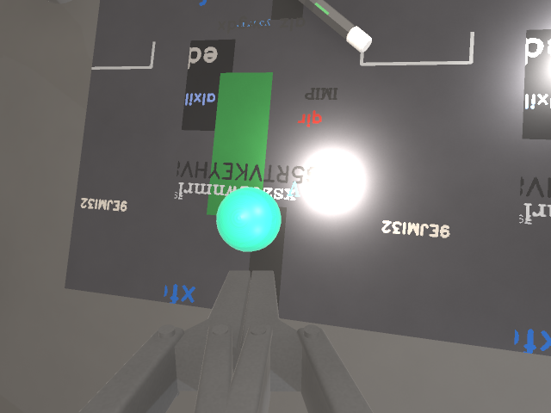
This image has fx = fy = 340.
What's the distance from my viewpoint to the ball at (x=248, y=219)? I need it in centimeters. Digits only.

18.8

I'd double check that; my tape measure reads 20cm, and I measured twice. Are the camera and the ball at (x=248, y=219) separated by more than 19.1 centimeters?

yes

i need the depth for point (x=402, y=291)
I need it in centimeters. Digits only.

21.9

